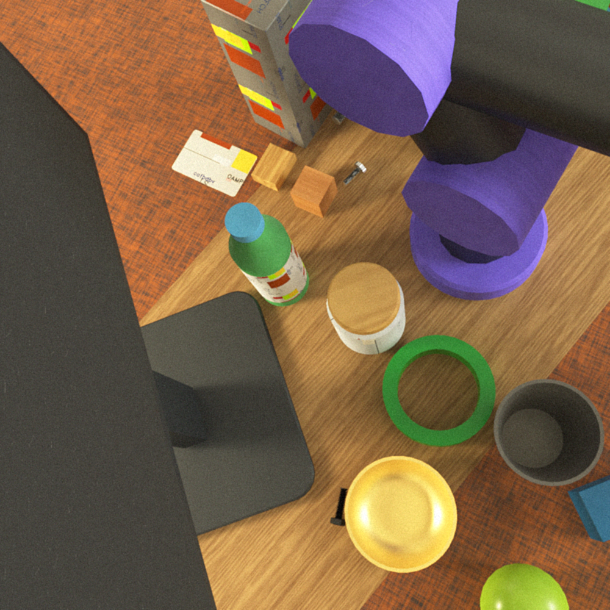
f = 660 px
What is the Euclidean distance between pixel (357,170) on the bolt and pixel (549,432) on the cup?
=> 0.325 meters
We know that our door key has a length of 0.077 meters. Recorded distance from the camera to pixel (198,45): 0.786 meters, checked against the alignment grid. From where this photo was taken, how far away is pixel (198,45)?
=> 0.786 meters
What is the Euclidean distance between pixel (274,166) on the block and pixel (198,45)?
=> 0.202 meters
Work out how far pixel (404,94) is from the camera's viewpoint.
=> 0.38 meters
